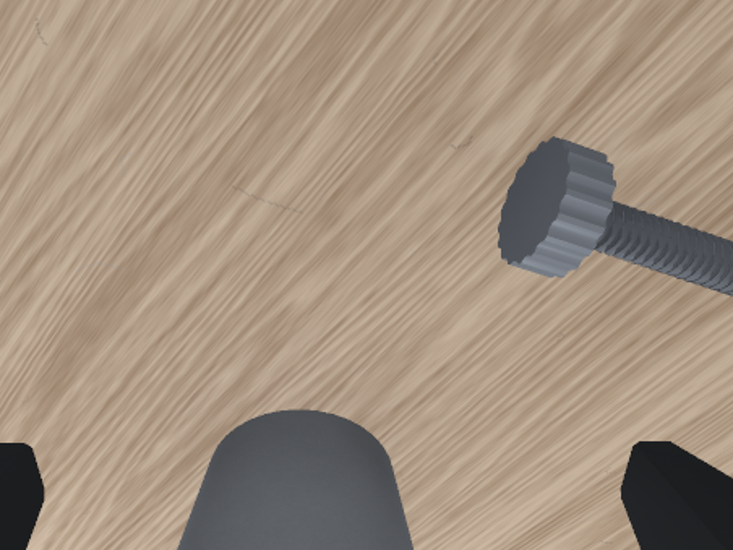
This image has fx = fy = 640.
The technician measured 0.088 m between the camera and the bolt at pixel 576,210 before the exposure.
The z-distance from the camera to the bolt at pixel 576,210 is 0.088 m.
